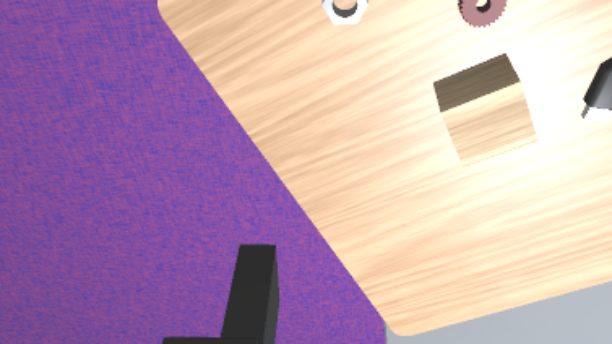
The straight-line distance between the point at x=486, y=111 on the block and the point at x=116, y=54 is 1.091 m.
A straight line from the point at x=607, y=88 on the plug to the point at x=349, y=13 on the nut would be 0.189 m long.
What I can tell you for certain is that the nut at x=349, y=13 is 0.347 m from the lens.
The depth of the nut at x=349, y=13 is 0.347 m.
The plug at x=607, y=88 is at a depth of 0.359 m.
